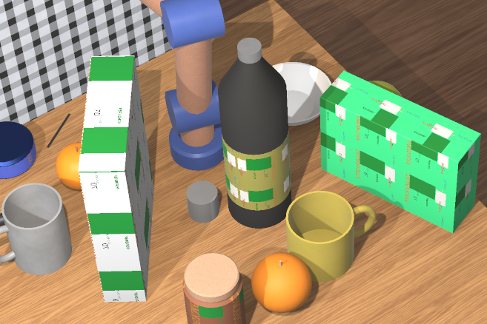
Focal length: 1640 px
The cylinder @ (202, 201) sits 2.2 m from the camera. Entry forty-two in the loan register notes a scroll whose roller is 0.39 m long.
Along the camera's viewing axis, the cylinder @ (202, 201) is 2.2 m out.
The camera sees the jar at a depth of 2 m.
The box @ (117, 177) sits 1.9 m from the camera.
